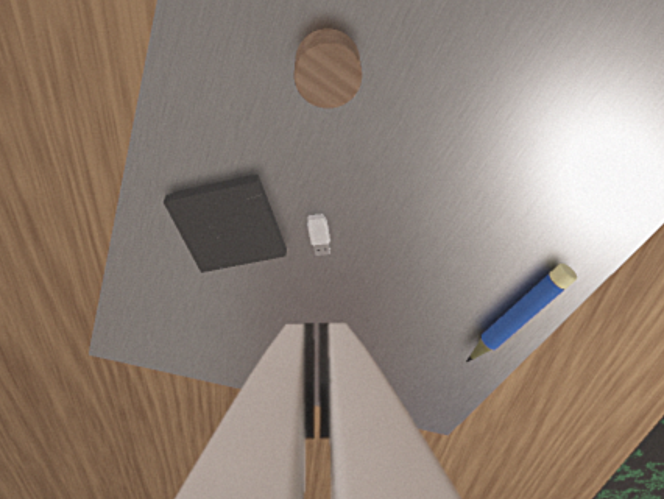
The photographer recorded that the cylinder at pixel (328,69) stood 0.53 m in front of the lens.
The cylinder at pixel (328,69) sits 0.53 m from the camera.
